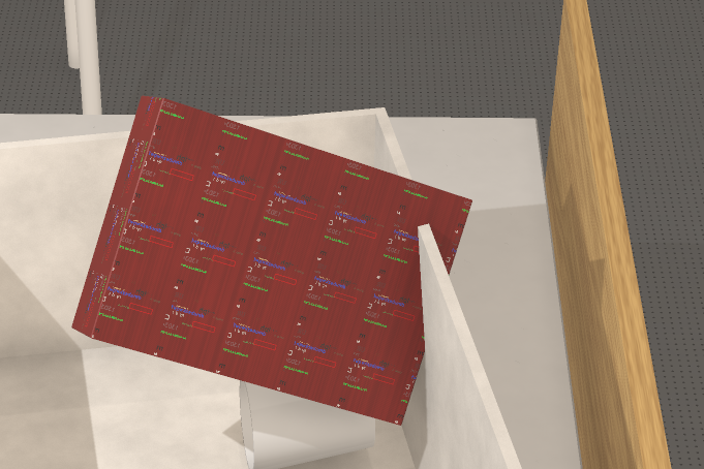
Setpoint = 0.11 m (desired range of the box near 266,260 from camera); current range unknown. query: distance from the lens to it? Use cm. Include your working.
True size ≈ 25.7 cm
Edges: (107, 211), (422, 310)
Size in pixels = √((422 - 107)² + (310 - 211)²) = 330 px
Focal length ≈ 2050 px
Distance from the camera = focal length · true size / size in pixels = 2050 · 25.7 / 330 = 159.7 cm
